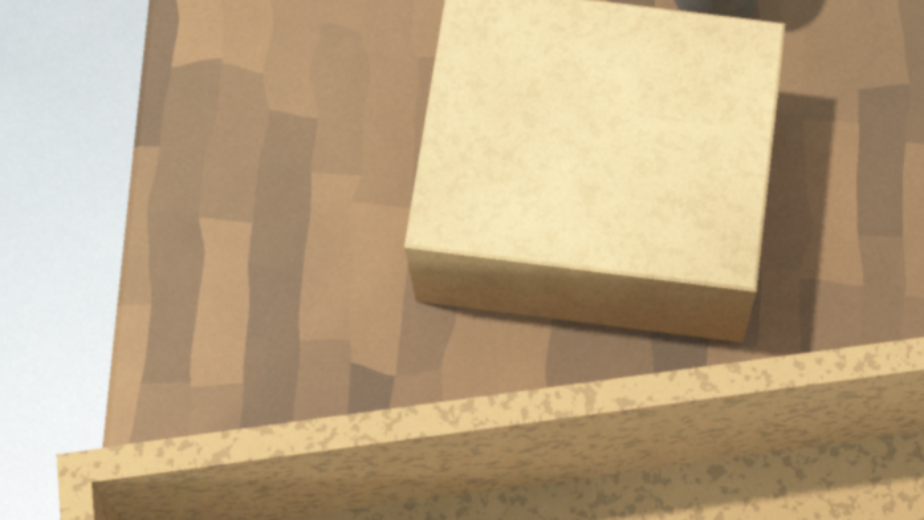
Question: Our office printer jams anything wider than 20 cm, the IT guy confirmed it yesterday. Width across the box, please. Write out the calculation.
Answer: Depth ~ 62.0 cm
Edges: (422, 140), (766, 183)
Apparent size = sqrt((766 - 422)**2 + (183 - 140)**2) = 347 px
Focal length ~ 2390 px
Real size = depth * apparent size / focal length = 62.0 * 347 / 2390 = 9.0 cm
